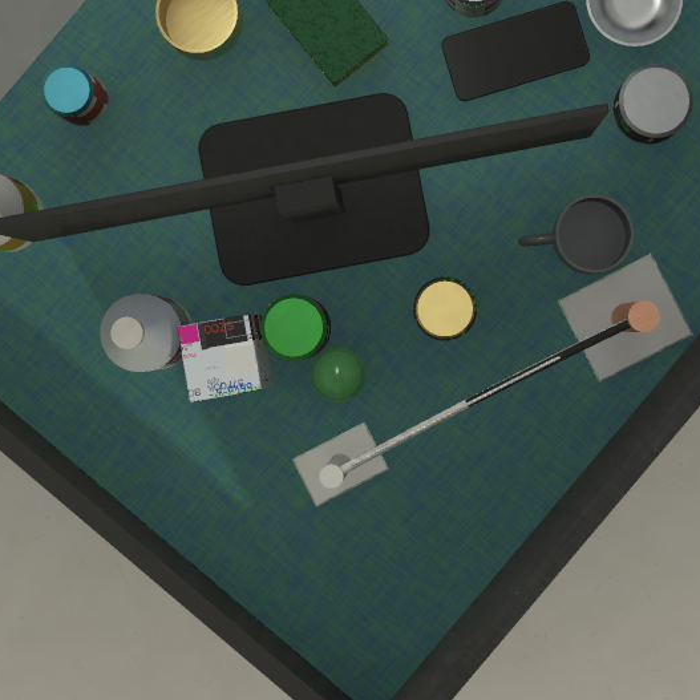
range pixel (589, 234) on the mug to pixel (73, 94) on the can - 0.5 m
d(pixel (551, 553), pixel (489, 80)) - 0.6 m
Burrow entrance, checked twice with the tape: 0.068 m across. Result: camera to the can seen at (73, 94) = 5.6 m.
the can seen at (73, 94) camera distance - 5.6 m
